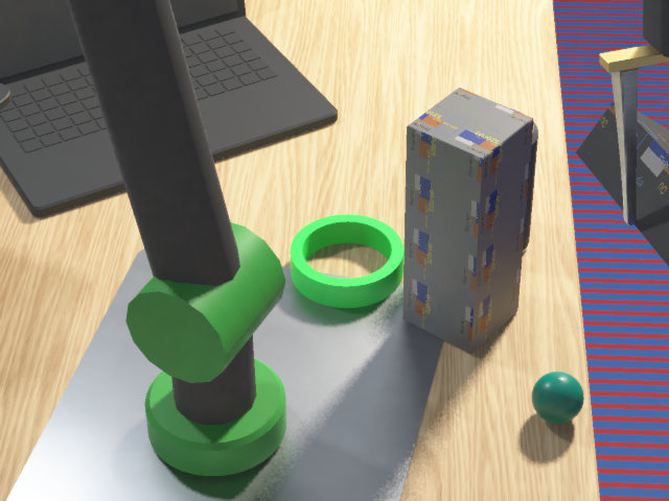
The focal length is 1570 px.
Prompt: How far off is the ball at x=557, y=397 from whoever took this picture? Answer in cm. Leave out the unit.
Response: 118.1

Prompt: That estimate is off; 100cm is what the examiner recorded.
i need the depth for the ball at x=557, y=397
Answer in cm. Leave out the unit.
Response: 100

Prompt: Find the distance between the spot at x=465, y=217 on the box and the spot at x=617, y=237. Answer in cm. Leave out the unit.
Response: 147.4

